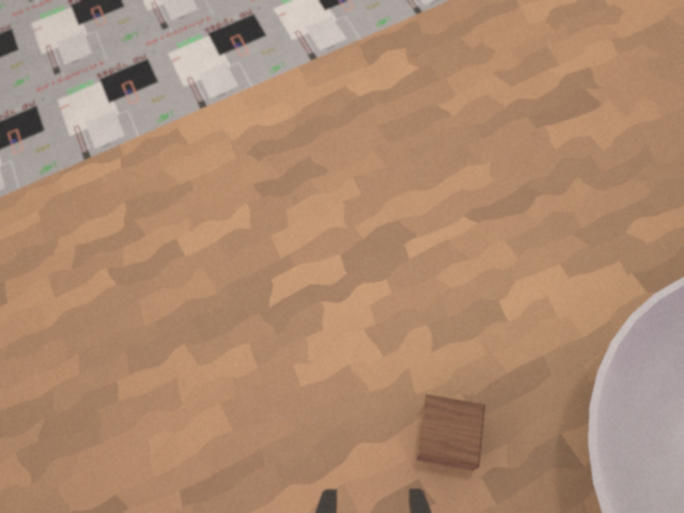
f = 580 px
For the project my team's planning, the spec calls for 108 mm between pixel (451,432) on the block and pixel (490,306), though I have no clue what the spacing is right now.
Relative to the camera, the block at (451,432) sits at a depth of 257 mm.
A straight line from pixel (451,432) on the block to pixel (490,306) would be 78 mm long.
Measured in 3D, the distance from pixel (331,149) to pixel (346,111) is 29 mm.
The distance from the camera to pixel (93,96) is 1270 mm.
